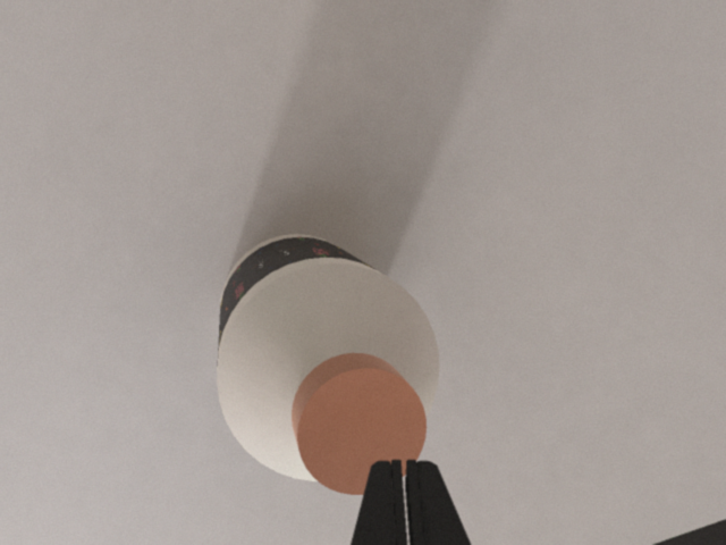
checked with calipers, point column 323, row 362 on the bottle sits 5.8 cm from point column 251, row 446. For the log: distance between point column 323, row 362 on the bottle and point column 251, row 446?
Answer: 5.8 cm
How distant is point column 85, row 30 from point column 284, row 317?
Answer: around 20.5 cm
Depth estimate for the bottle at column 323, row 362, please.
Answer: around 19.6 cm
